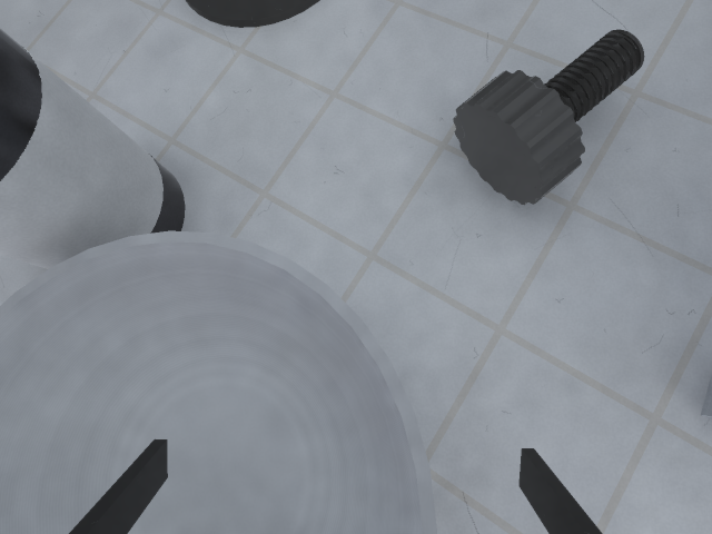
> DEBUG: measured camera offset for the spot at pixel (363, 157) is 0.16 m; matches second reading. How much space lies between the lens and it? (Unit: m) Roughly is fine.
0.16 m, going by the figure you gave.
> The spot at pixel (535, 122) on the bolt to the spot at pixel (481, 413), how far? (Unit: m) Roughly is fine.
I get 0.08 m.
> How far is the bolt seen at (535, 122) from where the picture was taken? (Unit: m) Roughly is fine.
0.12 m.
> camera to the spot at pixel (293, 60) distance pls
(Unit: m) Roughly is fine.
0.18 m from the camera.
